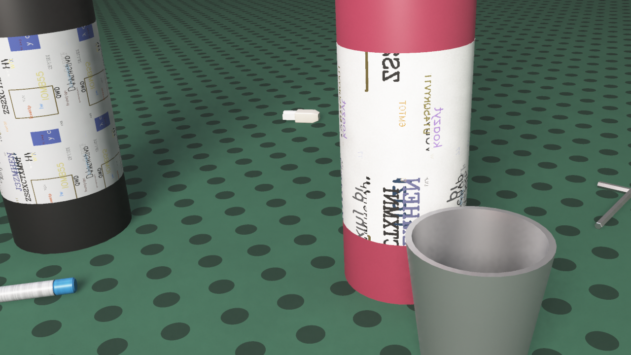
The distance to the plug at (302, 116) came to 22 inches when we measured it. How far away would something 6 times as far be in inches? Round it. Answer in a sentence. It works out to 132 inches.
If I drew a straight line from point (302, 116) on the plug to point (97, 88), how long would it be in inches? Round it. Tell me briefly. 9 inches
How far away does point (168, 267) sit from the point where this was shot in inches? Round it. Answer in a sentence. The depth is 13 inches.
